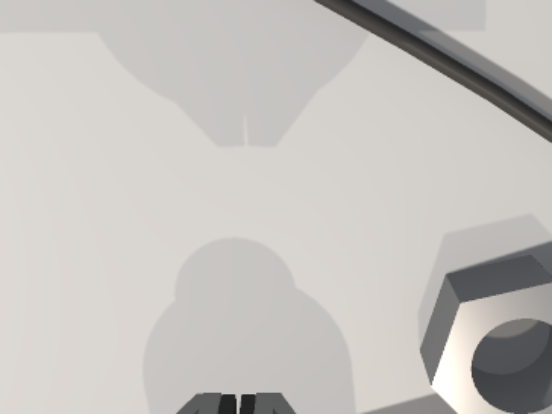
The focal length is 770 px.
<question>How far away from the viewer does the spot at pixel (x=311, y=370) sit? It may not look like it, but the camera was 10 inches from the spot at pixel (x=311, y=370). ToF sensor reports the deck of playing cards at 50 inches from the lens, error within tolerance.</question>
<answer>10 inches</answer>
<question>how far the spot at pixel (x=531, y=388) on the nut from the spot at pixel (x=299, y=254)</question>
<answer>~3.2 inches</answer>
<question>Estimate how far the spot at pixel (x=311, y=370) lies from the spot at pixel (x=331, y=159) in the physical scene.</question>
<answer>~2.8 inches</answer>
